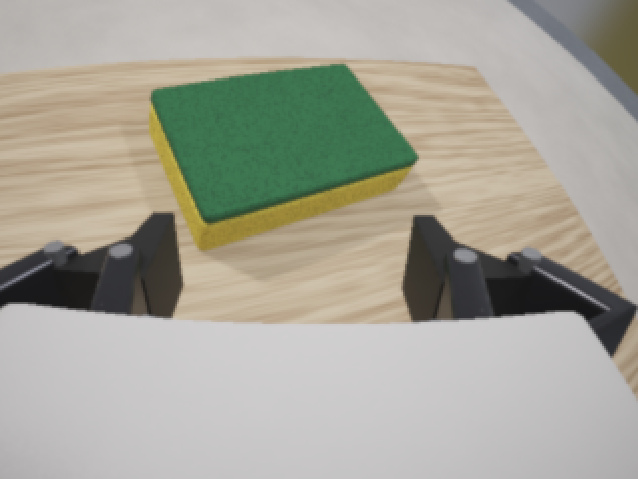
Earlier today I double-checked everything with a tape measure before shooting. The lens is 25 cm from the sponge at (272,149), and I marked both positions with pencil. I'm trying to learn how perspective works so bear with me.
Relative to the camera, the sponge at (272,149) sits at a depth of 25 cm.
